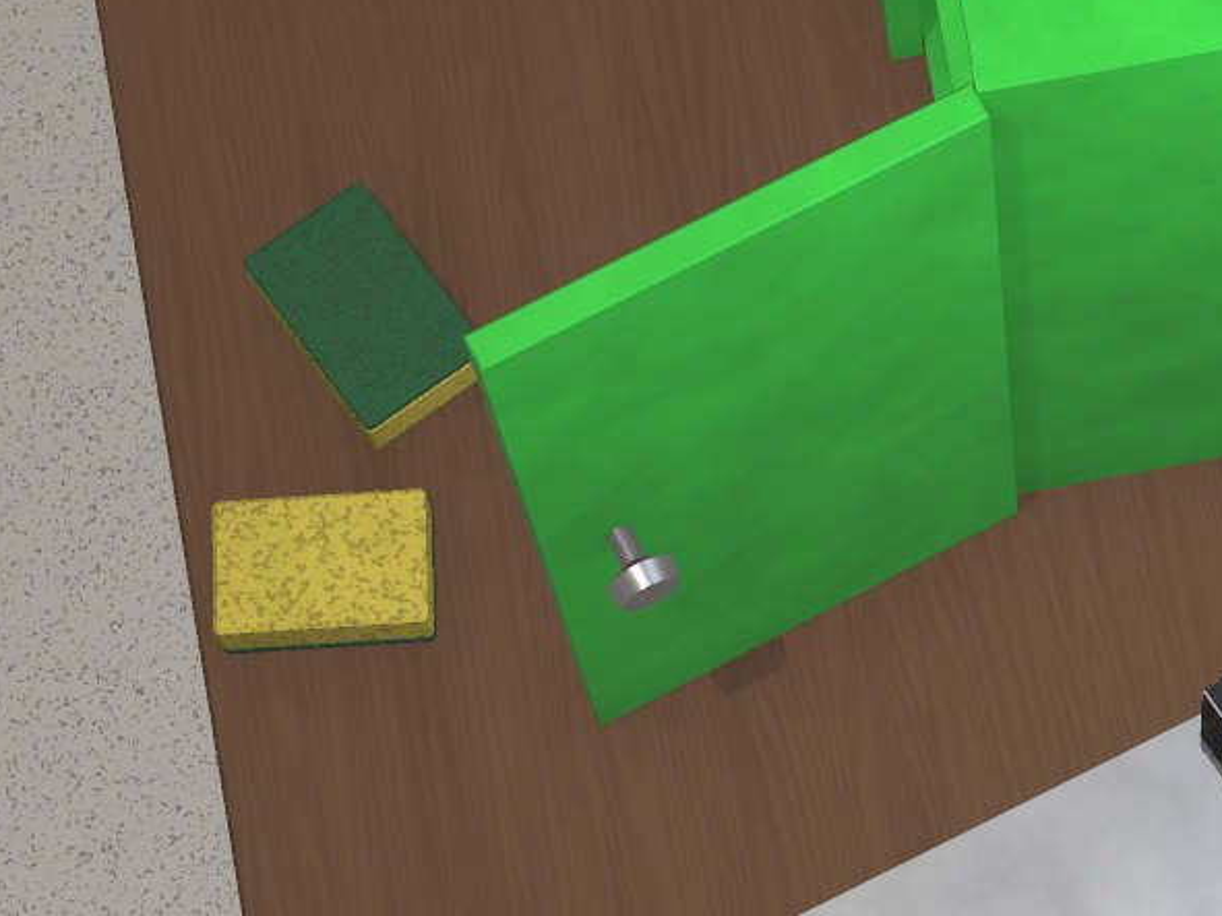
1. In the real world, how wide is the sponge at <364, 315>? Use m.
0.06 m
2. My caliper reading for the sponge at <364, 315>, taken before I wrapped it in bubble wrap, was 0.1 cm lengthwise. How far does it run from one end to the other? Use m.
That 0.1 cm doesn't fit this picture. I'd estimate 0.1 m.
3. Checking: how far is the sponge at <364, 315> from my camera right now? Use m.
2.32 m
